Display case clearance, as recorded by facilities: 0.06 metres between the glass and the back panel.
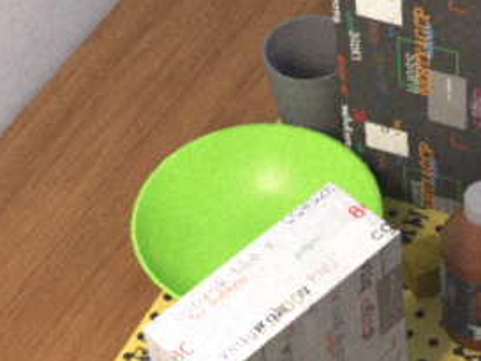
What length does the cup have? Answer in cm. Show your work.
Depth ≈ 136.7 cm
Edge pixels: (296, 16), (306, 126)
Span in pixels = √((306 − 296)² + (126 − 16)²) = 110 px
Focal length ≈ 1750 px
True span = depth × span in pixels ÷ focal length = 136.7 × 110 ÷ 1750 = 8.6 cm
